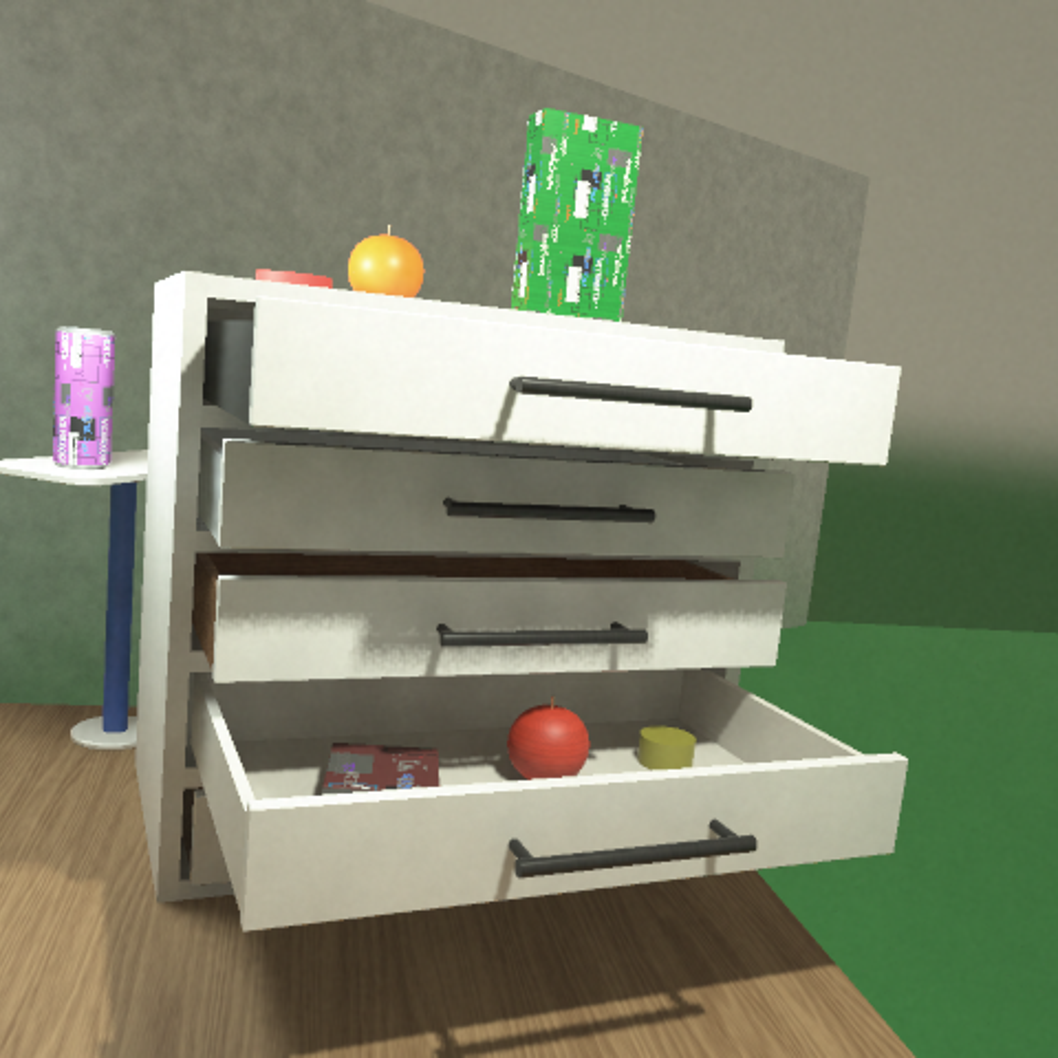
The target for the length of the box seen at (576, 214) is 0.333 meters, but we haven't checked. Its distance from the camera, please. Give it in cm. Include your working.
Physical span ≈ 16.0 cm
Edges: (564, 313), (586, 118)
Apparent span = √((586 − 564)² + (313 − 118)²) = 196 px
Focal length ≈ 1050 px
Depth = focal length × physical span ÷ apparent span = 1050 × 16.0 ÷ 196 = 85.7 cm
